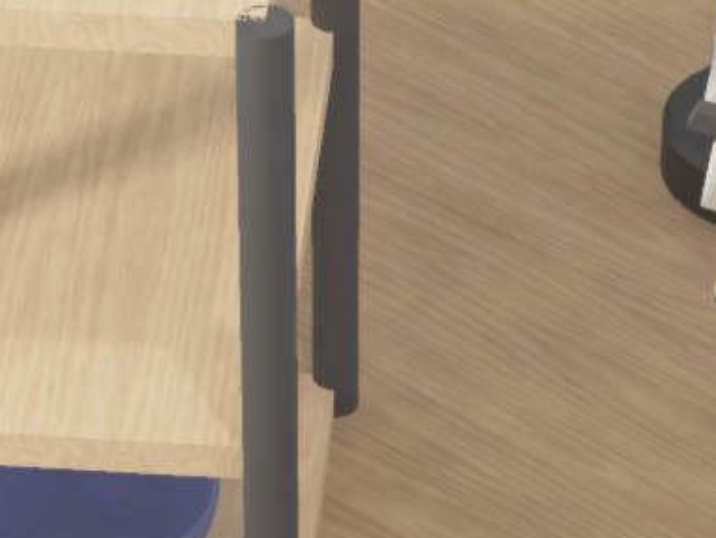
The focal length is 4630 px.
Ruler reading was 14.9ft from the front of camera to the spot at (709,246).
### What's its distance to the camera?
14.9ft

